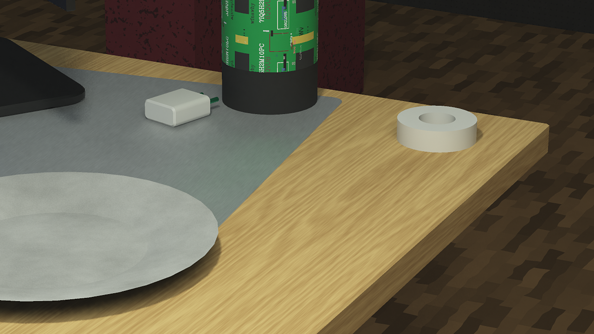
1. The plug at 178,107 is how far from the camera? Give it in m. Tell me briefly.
Depth: 1.58 m.
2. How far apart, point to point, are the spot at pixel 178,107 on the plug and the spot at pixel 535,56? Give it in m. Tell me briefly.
Estimated: 2.61 m.
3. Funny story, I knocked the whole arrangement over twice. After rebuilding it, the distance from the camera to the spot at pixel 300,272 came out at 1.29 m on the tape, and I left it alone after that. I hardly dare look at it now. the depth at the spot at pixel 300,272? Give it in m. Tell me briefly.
Using the given value, 1.29 m.
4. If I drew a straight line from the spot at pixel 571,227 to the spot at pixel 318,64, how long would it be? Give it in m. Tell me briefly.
Straight line: 0.71 m.
